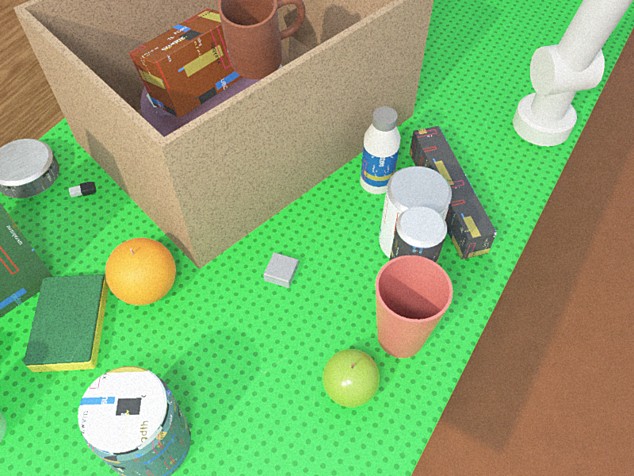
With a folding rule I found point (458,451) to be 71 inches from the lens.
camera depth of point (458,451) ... 71 inches.
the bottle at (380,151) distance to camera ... 39 inches.
